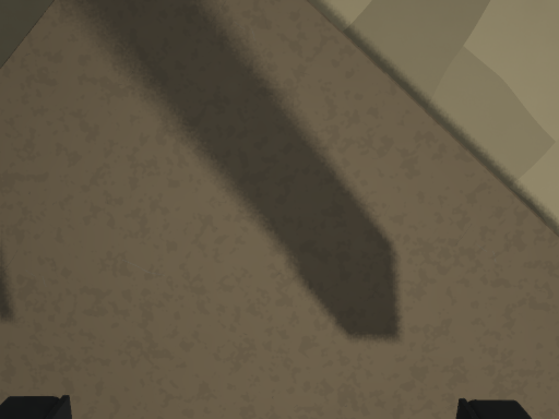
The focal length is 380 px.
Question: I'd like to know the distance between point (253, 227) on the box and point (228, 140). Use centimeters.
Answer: 2.5 centimetres.

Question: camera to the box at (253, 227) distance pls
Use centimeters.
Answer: 10.9 centimetres.

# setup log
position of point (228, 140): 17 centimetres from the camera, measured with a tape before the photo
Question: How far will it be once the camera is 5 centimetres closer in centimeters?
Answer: 12 centimetres.

